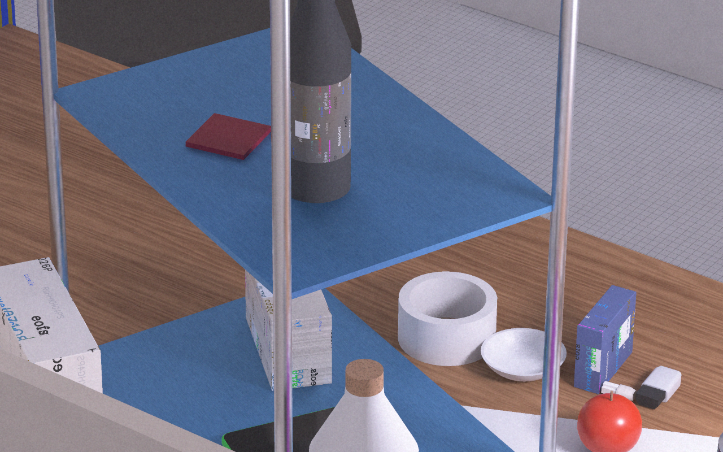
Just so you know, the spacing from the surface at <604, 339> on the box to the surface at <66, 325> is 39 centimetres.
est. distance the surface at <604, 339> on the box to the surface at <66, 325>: 39 centimetres
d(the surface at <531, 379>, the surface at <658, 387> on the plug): 9 centimetres
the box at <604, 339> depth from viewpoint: 197 centimetres
